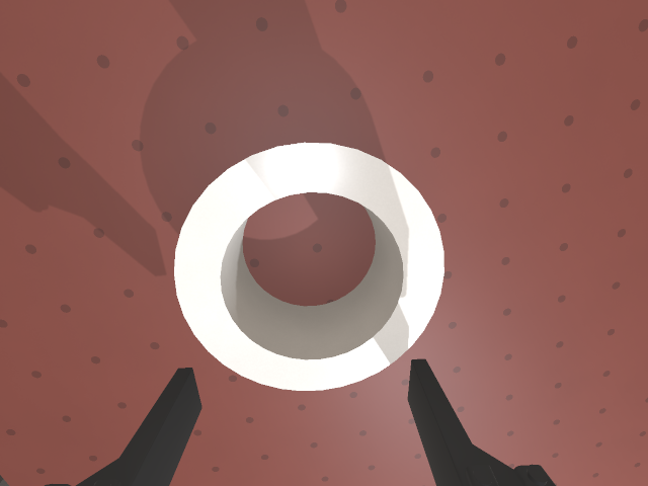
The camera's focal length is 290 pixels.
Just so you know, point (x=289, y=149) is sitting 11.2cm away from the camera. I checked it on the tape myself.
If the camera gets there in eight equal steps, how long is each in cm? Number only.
1.4

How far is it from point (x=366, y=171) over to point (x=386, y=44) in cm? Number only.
8.1

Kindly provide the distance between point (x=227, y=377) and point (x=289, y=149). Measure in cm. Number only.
16.7

